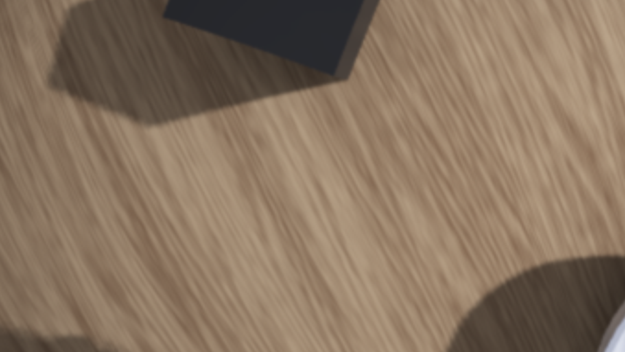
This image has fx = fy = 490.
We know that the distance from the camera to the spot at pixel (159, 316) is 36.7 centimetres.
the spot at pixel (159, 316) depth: 36.7 centimetres
